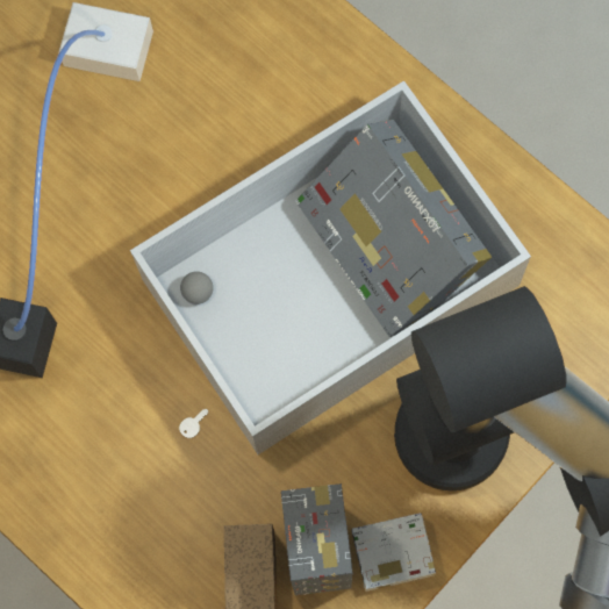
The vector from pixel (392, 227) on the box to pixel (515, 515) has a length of 2.9ft.
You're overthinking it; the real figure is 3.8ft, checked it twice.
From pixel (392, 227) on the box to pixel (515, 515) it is 3.8ft.
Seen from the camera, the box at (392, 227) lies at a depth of 8ft.
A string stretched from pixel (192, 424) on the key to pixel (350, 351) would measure 0.9ft.
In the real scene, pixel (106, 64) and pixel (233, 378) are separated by 1.8ft, point to point.
